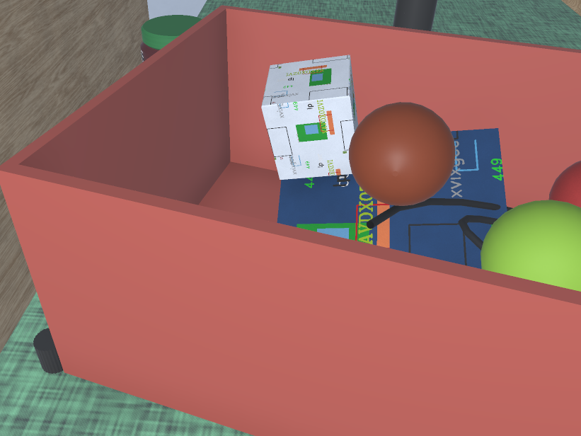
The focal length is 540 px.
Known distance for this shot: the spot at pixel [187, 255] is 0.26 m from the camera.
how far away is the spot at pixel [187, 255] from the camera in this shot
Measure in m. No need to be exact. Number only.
0.26
